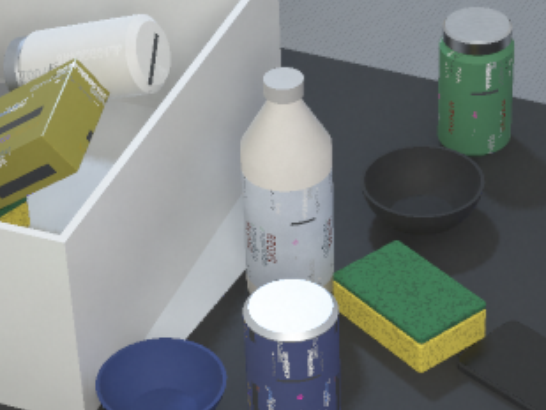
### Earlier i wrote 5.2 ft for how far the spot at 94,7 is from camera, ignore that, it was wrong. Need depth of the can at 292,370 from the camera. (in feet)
4.5 ft

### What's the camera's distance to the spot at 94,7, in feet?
5.7 ft

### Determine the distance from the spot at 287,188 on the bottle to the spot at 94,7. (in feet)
1.1 ft

